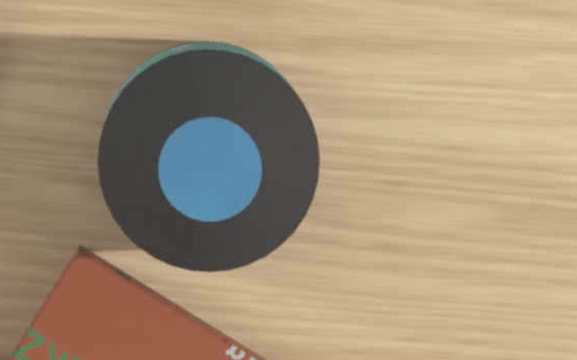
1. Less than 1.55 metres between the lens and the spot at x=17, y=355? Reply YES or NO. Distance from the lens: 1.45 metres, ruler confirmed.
YES.
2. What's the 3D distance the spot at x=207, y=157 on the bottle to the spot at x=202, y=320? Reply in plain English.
It comes to 0.16 metres.
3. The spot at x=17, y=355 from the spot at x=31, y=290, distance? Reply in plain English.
Straight line: 0.03 metres.
